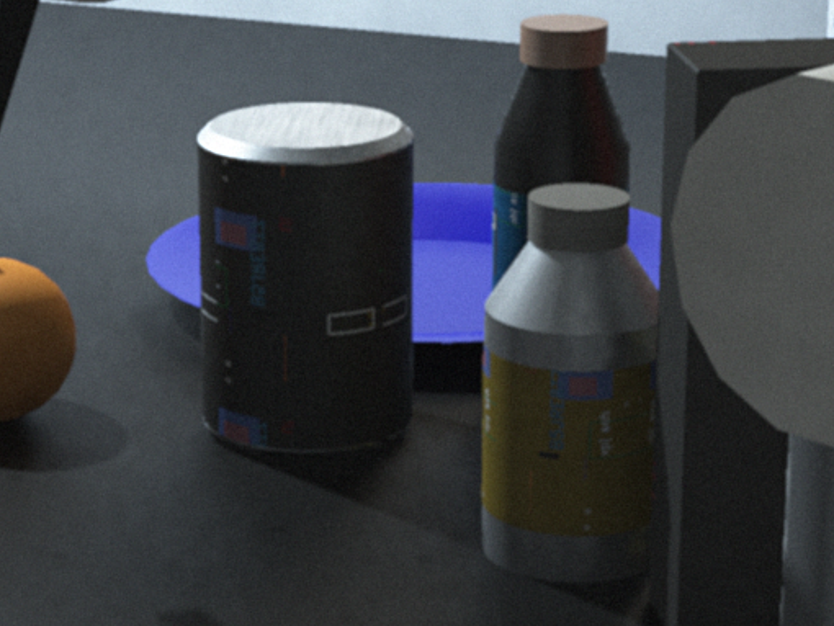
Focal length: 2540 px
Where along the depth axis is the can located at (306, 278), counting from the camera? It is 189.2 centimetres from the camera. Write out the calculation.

Depth ~ 189.2 cm, as given
So the depth is 189.2 cm.
